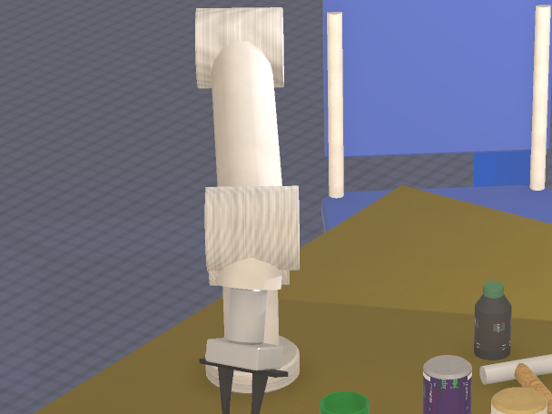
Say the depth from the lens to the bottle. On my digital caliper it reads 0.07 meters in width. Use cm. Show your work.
Physical size = 7.0 cm (your figure)
Edge pixels: (475, 320), (510, 321)
Size in the image = sqrt((510 - 475)^2 + (321 - 320)^2) = 35 px
Focal length: about 2540 px
Distance = focal length * physical size / size in the image = 2540 * 7.0 / 35 = 508.0 cm
